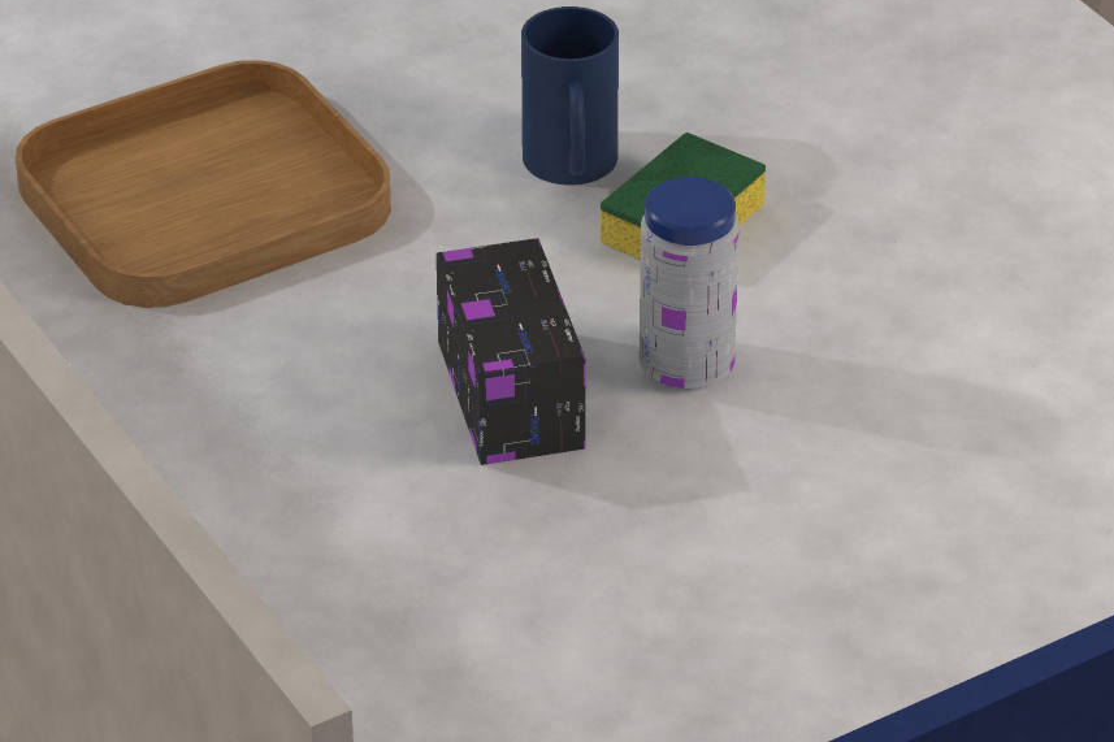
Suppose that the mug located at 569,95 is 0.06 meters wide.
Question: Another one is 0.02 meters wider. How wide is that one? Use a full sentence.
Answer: Going by the figure you gave, it's 0.08 meters.

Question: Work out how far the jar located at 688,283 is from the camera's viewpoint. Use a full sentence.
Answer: The camera is separated from the jar located at 688,283 by 2.32 meters.

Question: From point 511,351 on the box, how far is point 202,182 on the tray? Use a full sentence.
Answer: The 3D distance between point 511,351 on the box and point 202,182 on the tray comes to 0.33 meters.

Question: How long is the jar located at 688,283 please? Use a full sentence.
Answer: Along its longest axis, the jar located at 688,283 measures 0.13 meters.

